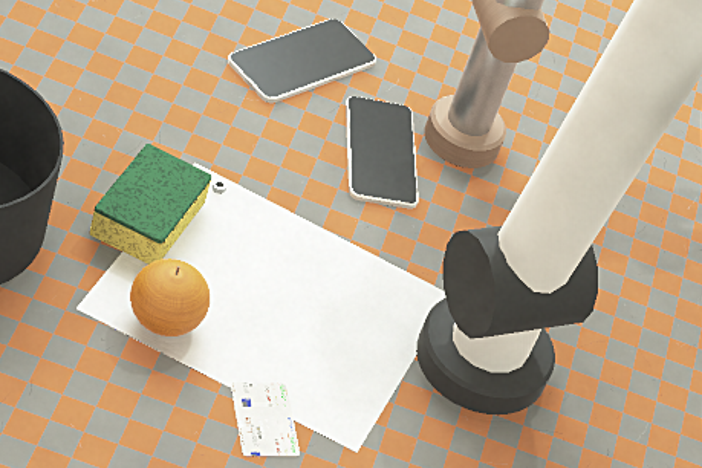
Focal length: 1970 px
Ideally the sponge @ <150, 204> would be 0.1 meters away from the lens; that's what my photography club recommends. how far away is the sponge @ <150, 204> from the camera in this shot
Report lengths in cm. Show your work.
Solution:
Physical size ~ 8.3 cm
Edge pixels: (117, 179), (183, 229)
Size in pixels = sqrt((183 - 117)**2 + (229 - 179)**2) = 83 px
Depth = focal length * physical size / size in pixels = 1970 * 8.3 / 83 = 197.0 cm
